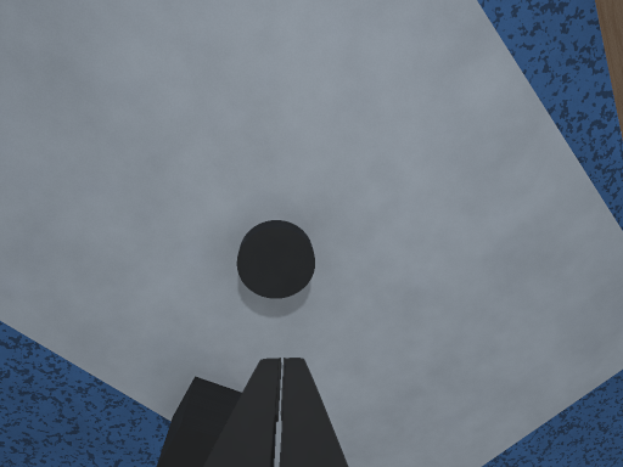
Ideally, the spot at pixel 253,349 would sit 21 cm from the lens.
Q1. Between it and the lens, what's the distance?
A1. Depth: 28.3 cm.

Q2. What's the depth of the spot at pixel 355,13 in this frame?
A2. Close to 20.6 cm.

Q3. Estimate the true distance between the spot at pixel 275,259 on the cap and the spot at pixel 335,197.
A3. It's about 5.9 cm.

